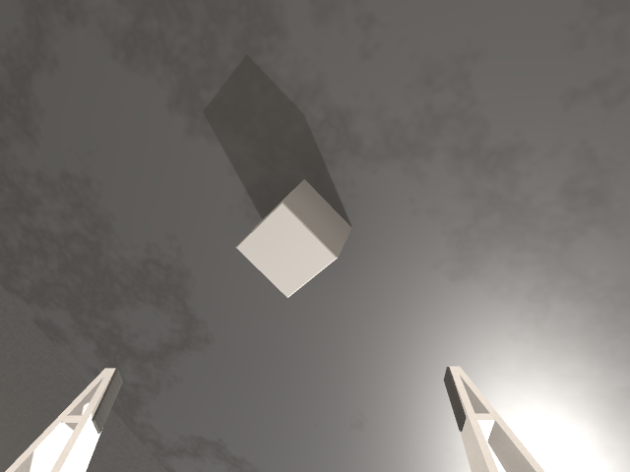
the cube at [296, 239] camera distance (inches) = 10
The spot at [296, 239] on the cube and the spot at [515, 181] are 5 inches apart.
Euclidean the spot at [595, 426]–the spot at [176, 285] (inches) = 12
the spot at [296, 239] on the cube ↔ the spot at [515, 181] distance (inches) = 5
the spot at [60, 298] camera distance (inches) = 15
